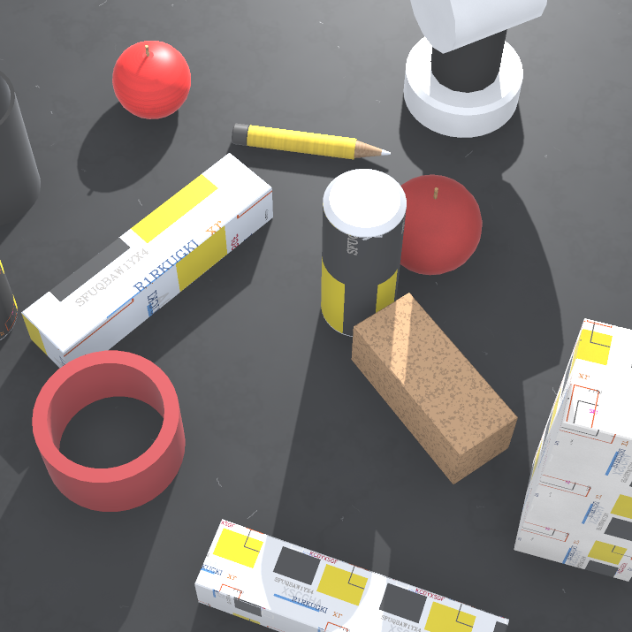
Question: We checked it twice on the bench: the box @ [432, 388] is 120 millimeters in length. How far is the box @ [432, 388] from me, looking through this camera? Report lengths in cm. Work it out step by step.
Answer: True size = 12.0 cm, as given
Endpoints: (374, 314), (491, 458)
Size in the image = √((491 − 374)² + (458 − 314)²) = 186 px
Focal length ≈ 1290 px
Depth = focal length × true size / size in the image = 1290 × 12.0 / 186 = 83.2 cm
